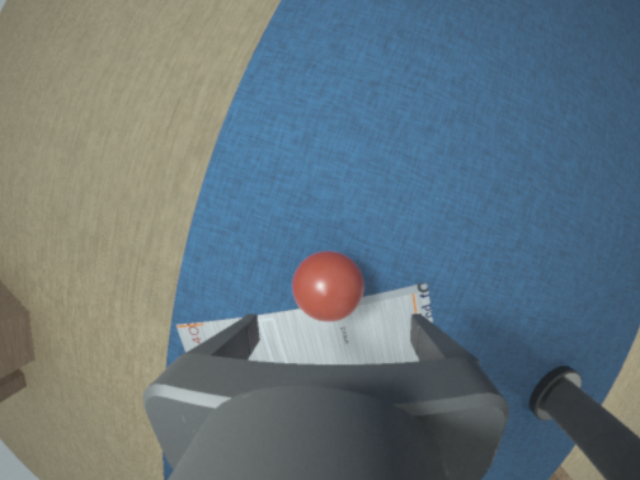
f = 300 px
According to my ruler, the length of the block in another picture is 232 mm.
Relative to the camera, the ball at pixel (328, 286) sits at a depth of 245 mm.
